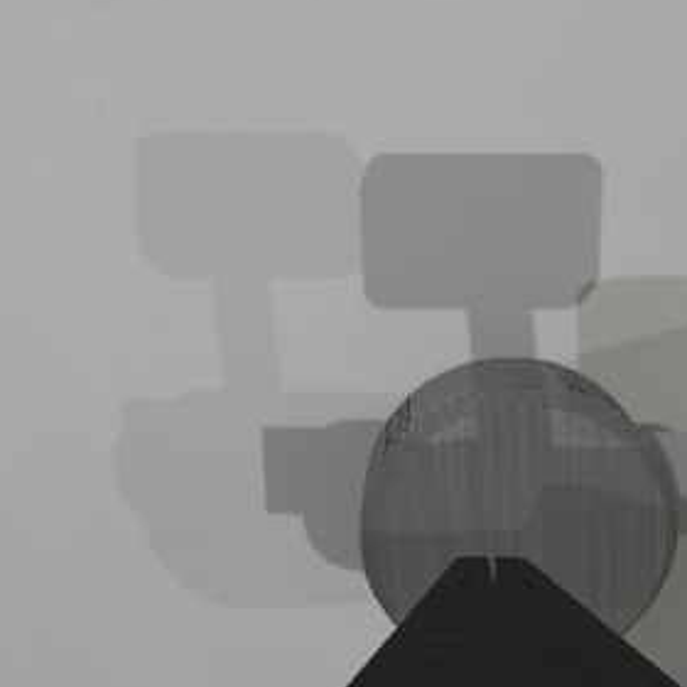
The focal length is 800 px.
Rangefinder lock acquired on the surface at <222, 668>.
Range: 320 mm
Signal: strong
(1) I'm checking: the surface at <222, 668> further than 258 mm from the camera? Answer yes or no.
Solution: yes
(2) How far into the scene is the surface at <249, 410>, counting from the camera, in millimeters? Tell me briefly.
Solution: Depth: 292 mm.
